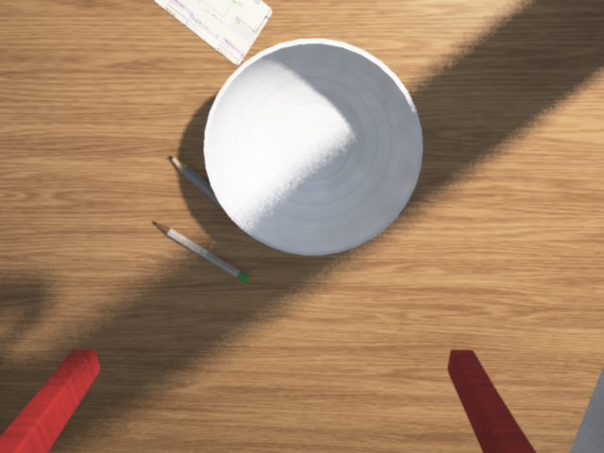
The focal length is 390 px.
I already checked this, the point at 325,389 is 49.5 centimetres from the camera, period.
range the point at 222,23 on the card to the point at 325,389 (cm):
42.1
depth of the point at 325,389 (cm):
49.5
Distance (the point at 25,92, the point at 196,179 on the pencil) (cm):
17.4
